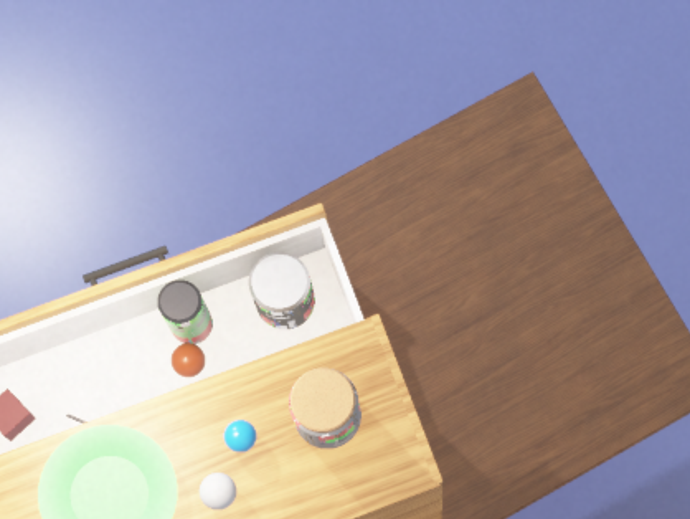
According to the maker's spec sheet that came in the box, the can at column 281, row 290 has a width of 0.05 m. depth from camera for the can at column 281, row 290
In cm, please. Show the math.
Real size: about 5.0 cm (as stated)
Endpoints: (253, 300), (311, 281)
Apparent size = sqrt((311 - 253)^2 + (300 - 281)^2) = 61 px
Focal length: about 2120 px
Distance = focal length * real size / apparent size = 2120 * 5.0 / 61 = 173.8 cm
